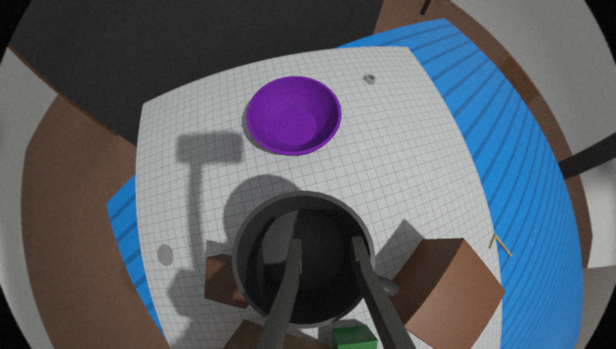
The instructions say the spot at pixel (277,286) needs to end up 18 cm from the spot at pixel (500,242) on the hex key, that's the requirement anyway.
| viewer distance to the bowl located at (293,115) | 21.9 cm |
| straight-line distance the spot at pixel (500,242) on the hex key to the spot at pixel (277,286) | 29.7 cm |
